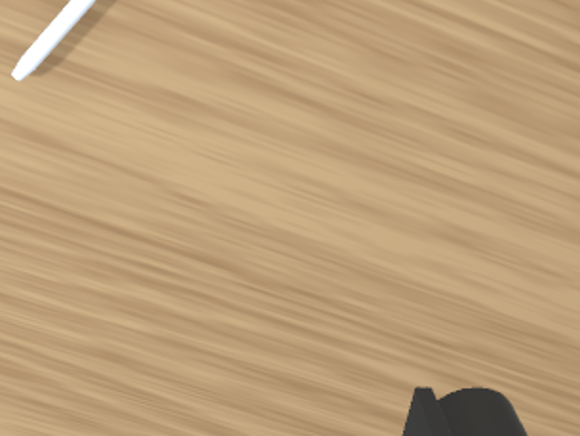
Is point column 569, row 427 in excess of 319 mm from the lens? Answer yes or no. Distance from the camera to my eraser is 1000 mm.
yes
